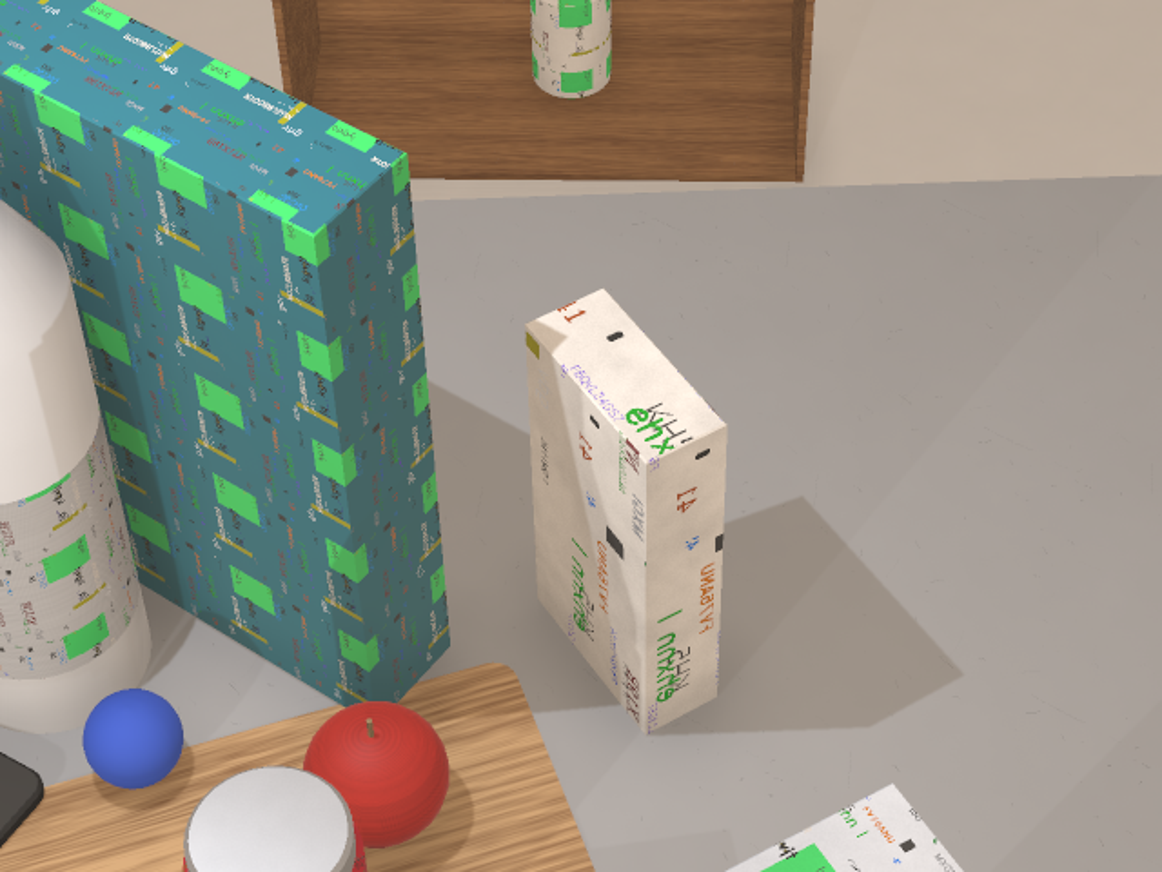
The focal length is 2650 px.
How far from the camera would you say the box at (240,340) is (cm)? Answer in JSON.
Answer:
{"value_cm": 102.1}
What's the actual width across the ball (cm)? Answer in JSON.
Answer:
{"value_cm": 4.1}
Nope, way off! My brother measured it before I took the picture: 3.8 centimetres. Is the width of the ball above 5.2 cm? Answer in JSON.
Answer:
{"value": false}
